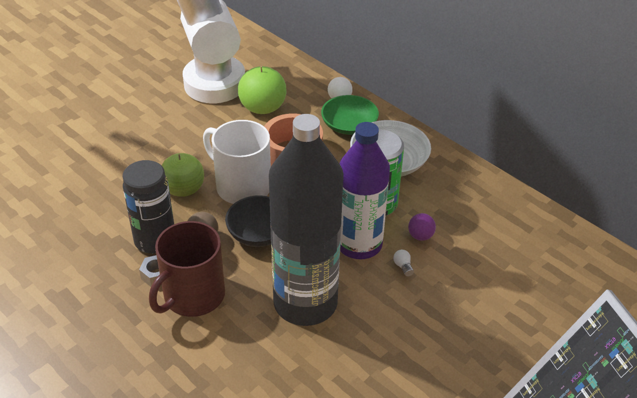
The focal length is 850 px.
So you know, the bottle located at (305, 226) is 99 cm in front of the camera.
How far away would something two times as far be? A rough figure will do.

198 cm.

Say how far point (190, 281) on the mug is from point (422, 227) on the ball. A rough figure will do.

About 34 cm.

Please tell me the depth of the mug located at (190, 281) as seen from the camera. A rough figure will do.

About 108 cm.

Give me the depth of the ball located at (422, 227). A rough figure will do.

About 121 cm.

